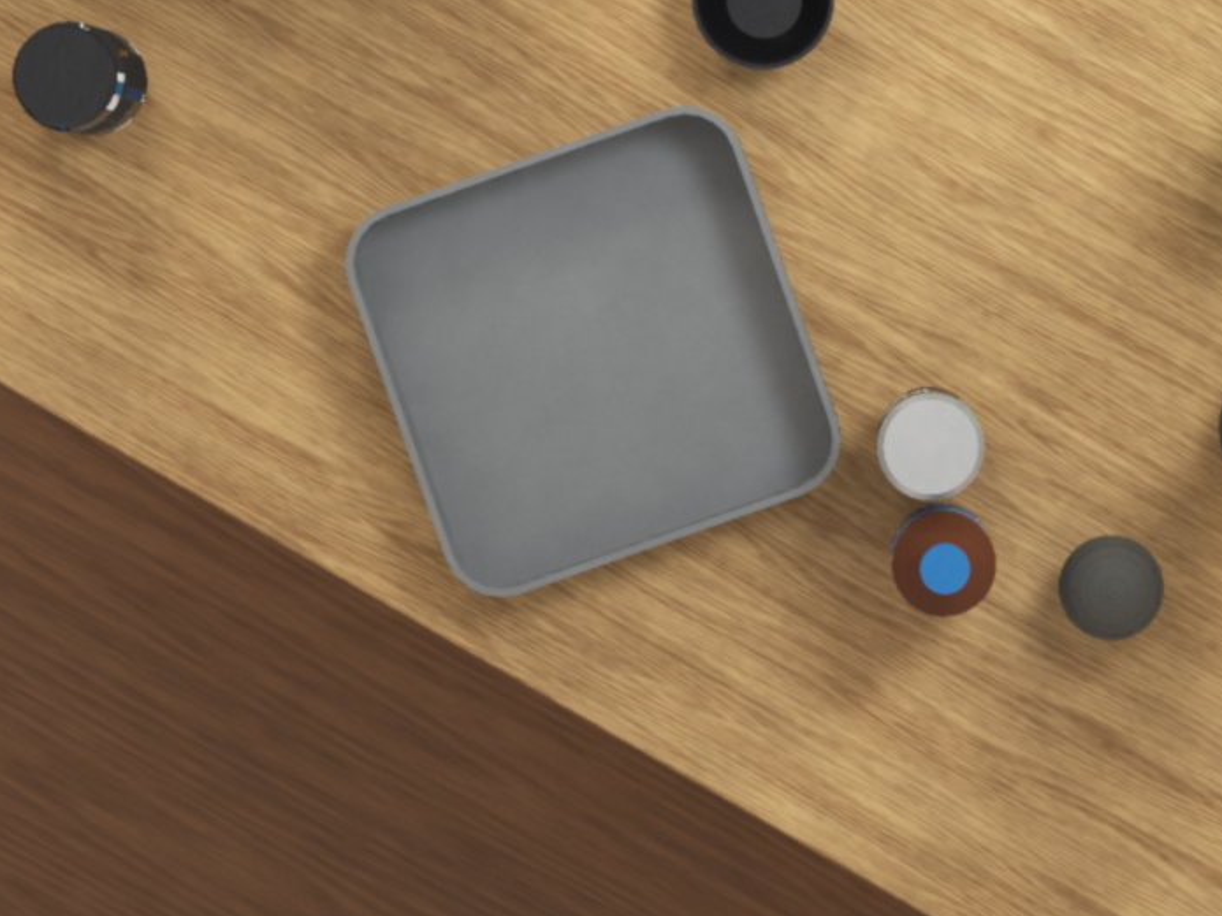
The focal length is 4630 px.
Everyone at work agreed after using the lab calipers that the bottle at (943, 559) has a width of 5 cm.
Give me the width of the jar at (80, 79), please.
5 cm wide.

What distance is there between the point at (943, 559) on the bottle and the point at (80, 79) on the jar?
I get 48 cm.

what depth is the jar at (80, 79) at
The camera is 226 cm from the jar at (80, 79).

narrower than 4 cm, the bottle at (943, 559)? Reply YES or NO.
NO

